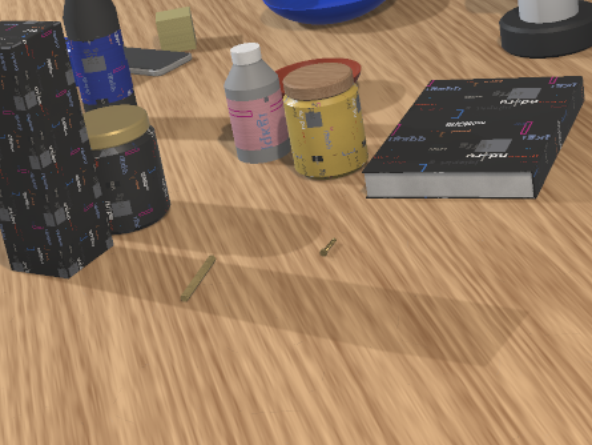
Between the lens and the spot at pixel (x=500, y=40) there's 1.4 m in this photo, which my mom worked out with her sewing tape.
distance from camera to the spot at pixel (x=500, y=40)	1.4 m.
